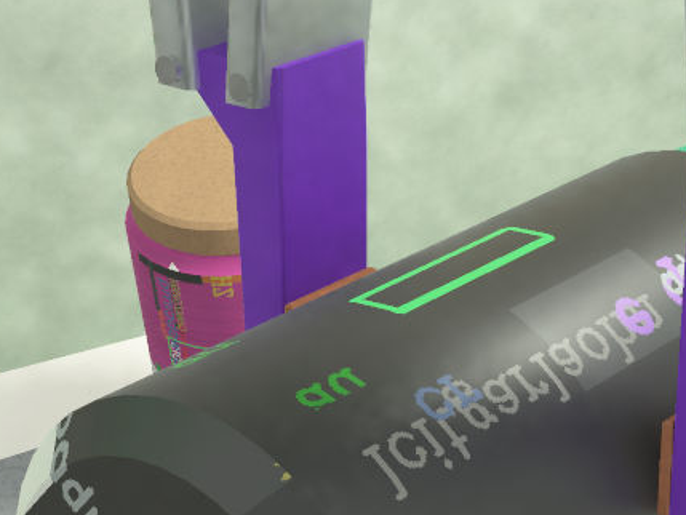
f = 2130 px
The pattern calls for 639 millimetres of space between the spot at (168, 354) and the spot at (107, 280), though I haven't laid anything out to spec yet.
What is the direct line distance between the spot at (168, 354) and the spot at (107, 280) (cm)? Straight line: 47.1 cm.
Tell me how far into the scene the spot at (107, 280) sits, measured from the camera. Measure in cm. It's roughly 127.4 cm from the lens.
